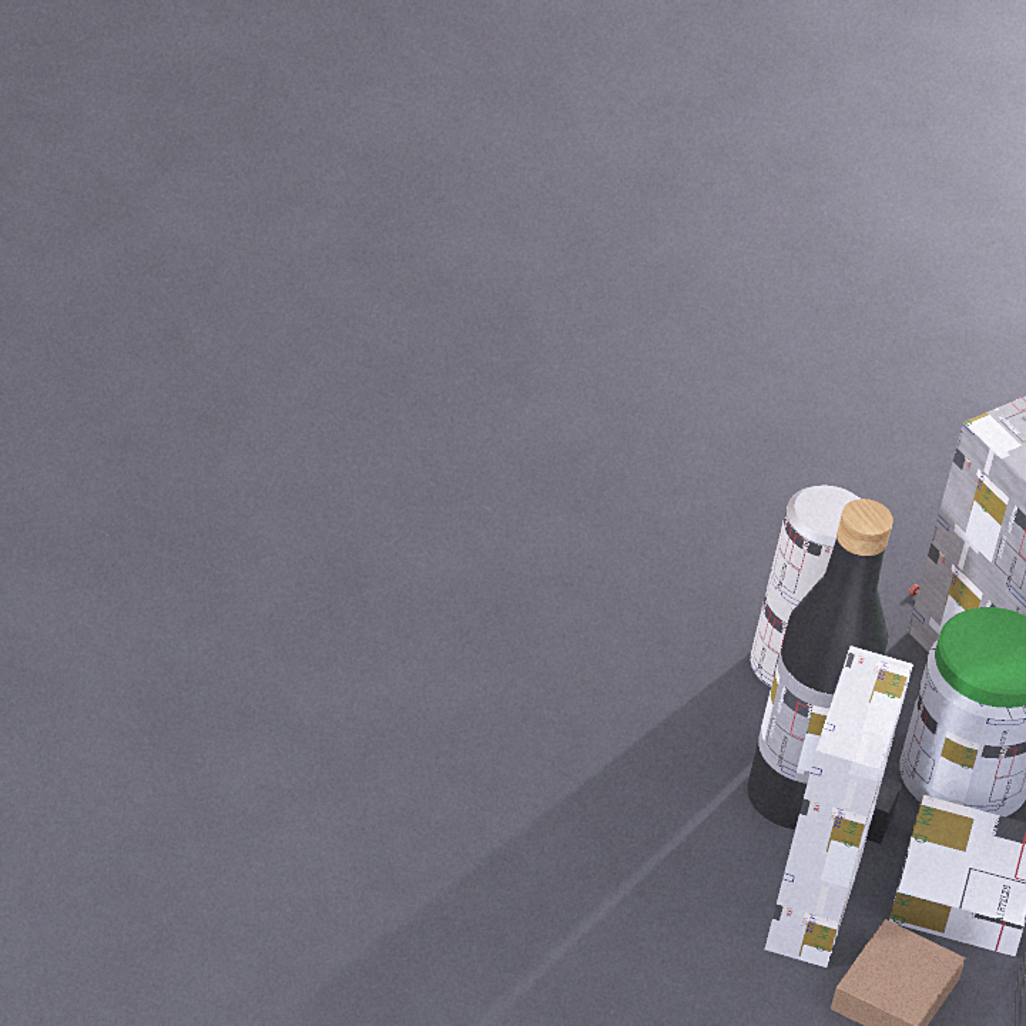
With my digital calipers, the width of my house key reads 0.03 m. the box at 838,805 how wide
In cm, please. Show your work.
Depth ~ 386.8 cm
Edges: (804, 797), (870, 815)
Apparent size = sqrt((870 - 804)**2 + (815 - 797)**2) = 68 px
Focal length ~ 6750 px
Real size = depth * apparent size / focal length = 386.8 * 68 / 6750 = 3.9 cm
